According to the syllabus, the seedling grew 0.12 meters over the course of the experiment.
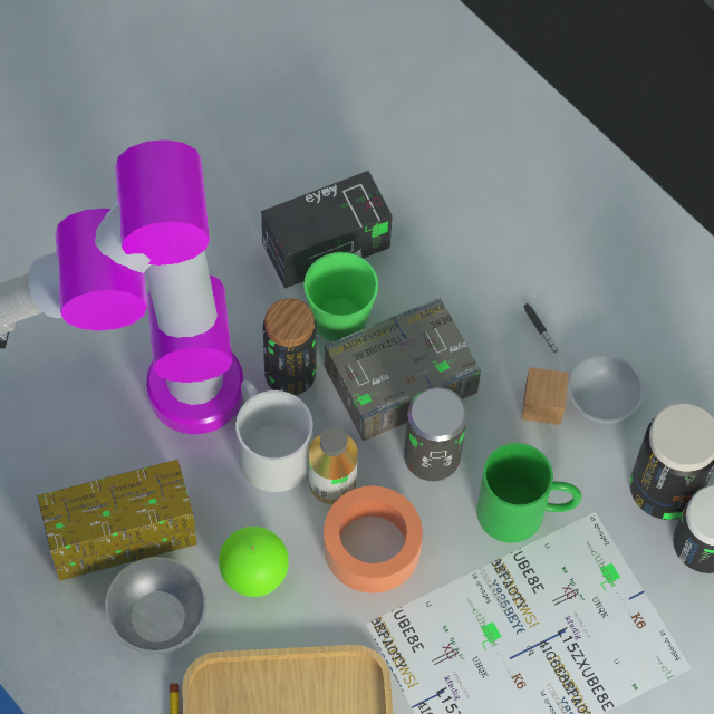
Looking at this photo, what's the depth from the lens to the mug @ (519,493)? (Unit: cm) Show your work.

Physical size: about 10.9 cm
Edges: (484, 529), (549, 464)
Size in pixels = sqrt((549 - 484)^2 + (529 - 464)^2) = 92 px
Focal length: about 2160 px
Depth = focal length * physical size / size in pixels = 2160 * 10.9 / 92 = 255.9 cm
